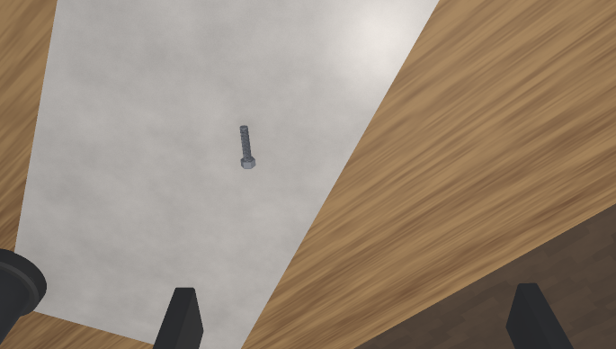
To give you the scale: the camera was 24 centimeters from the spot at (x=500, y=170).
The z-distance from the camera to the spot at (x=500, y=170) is 24 centimeters.
